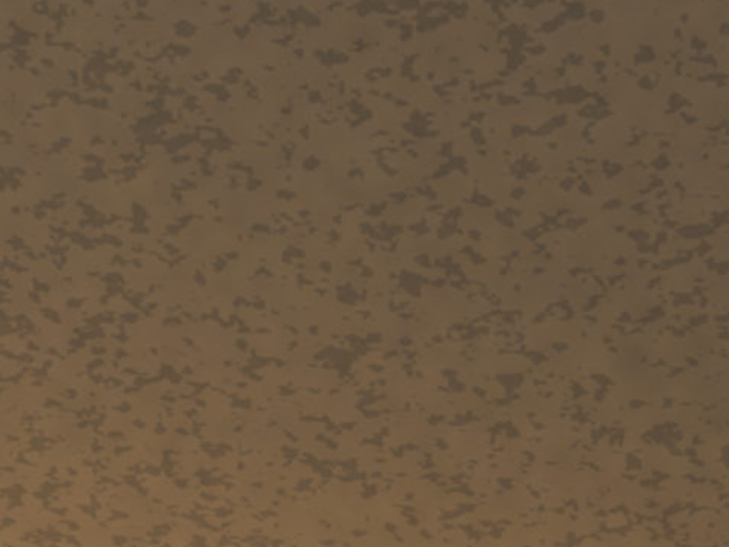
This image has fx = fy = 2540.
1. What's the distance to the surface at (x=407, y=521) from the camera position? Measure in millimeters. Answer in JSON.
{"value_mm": 296}
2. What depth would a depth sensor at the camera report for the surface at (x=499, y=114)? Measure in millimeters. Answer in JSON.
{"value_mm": 246}
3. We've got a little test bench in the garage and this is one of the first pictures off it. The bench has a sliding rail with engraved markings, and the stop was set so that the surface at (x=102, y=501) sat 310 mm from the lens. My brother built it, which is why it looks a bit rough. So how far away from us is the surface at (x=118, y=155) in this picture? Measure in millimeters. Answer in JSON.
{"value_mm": 264}
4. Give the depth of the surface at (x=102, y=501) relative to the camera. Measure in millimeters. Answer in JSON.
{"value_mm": 310}
